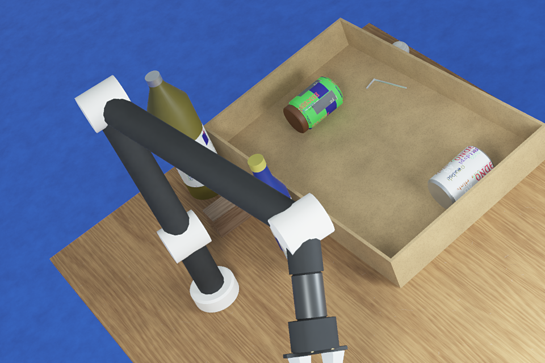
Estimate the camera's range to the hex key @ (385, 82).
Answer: Seen from the camera, the hex key @ (385, 82) lies at a depth of 2.39 meters.
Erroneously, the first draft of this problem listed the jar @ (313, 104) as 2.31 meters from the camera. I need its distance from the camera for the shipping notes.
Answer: The jar @ (313, 104) sits 2.32 meters from the camera.
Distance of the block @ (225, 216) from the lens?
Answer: The distance from the camera to the block @ (225, 216) is 2.21 meters.
